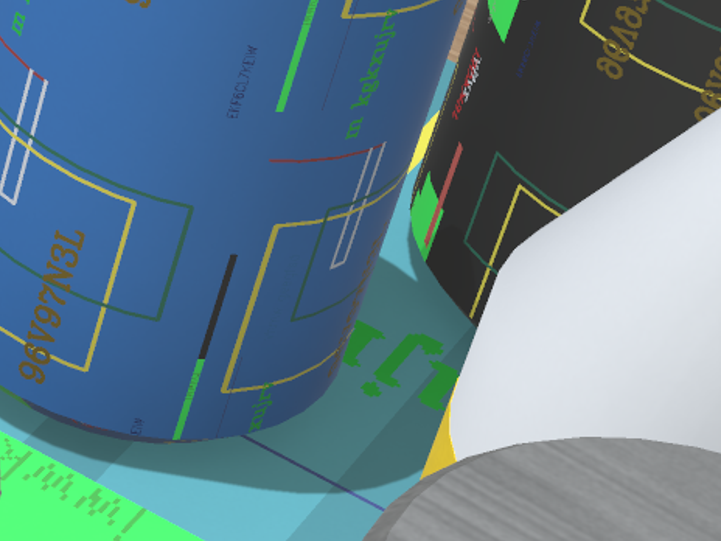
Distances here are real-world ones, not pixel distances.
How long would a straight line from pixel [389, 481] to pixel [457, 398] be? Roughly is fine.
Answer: About 0.14 meters.
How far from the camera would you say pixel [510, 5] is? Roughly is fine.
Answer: About 0.53 meters.
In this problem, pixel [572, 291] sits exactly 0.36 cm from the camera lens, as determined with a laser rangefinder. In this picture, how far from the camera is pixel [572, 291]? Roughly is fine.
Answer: I think there's been a mix-up: it looks like 0.36 meters, not 0.36 cm.
